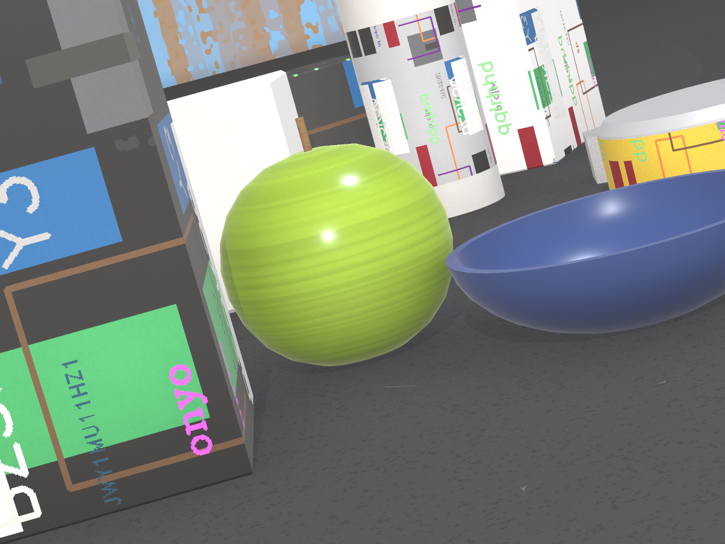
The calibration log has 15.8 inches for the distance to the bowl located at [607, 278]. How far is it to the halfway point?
7.9 inches
